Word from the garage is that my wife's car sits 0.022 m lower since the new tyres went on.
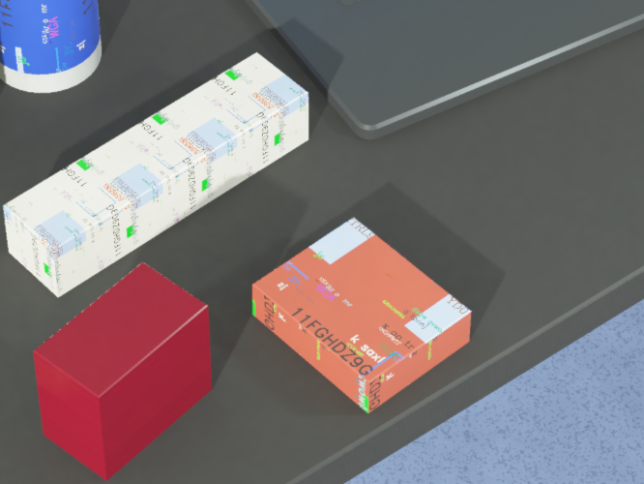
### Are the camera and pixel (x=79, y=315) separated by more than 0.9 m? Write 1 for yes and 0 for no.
1

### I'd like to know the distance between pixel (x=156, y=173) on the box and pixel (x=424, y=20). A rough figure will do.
0.2 m.

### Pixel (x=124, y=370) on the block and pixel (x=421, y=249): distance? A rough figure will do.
0.2 m.

